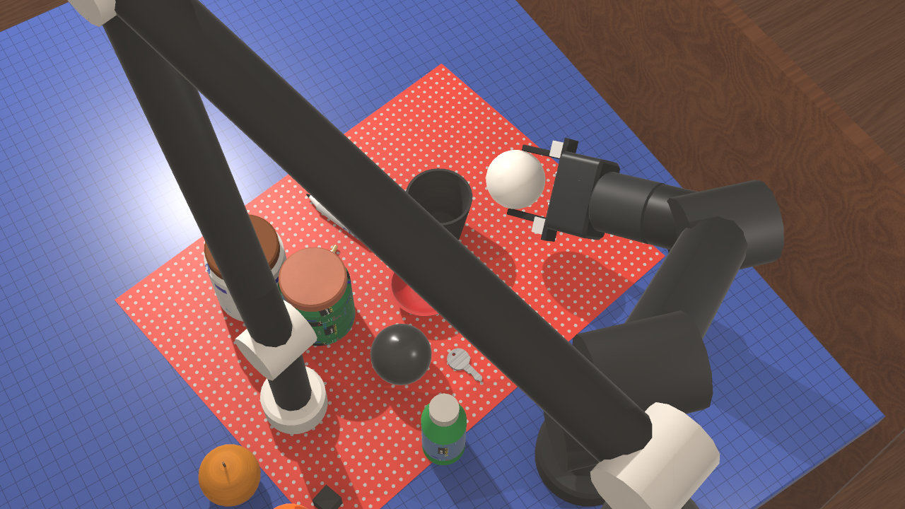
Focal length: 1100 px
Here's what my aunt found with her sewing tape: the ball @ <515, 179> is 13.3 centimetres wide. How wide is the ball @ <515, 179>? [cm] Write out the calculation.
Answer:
Actual size = 13.3 cm (your figure)
There's nothing to calculate: the width is 13.3 cm.
